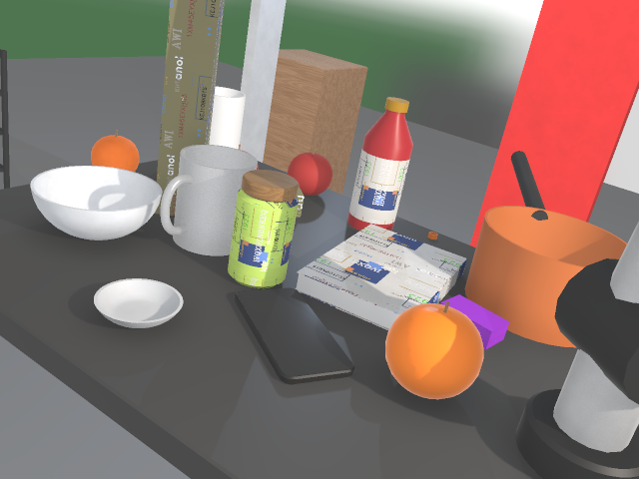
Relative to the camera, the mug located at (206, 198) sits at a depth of 0.695m.
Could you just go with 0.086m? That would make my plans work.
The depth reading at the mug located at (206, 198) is 0.695m.
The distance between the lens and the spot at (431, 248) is 0.798m.
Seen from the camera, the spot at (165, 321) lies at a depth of 0.565m.
